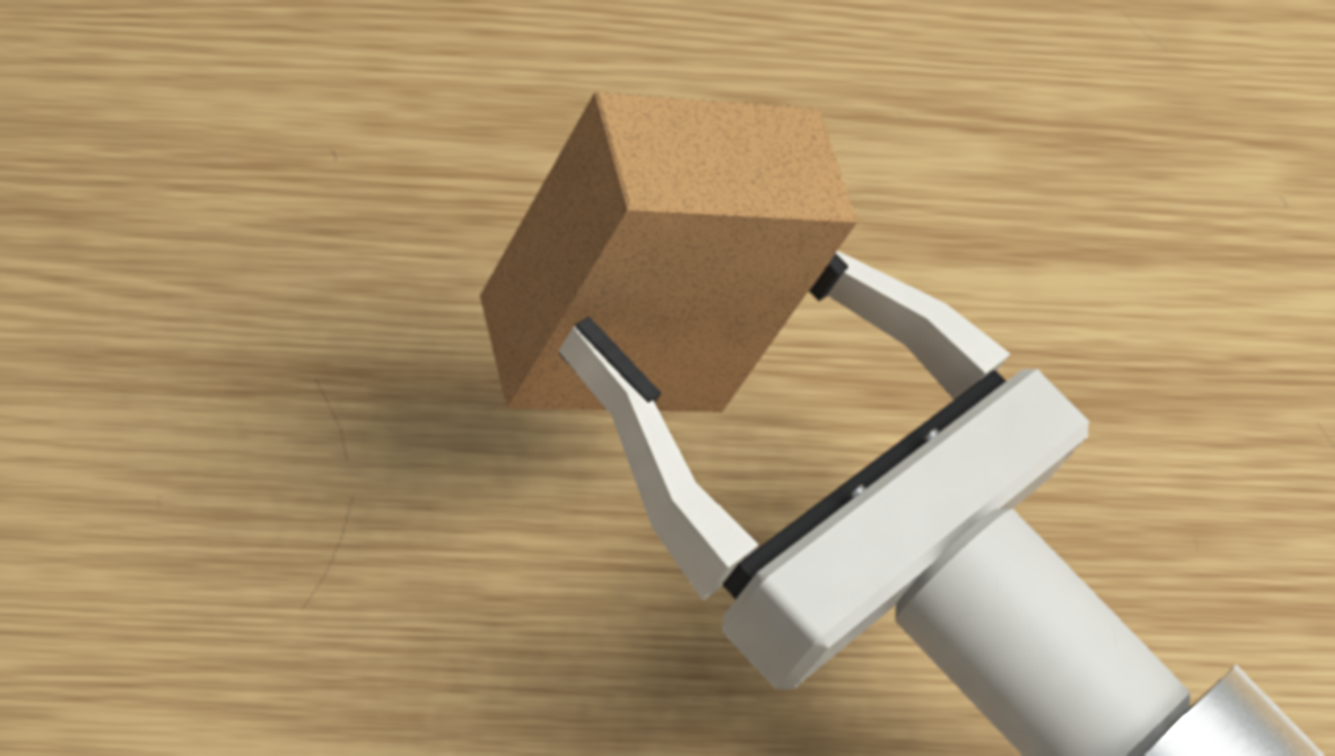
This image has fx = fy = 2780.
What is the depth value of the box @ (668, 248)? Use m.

about 0.73 m

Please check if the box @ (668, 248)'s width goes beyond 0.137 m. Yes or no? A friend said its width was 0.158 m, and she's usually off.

no

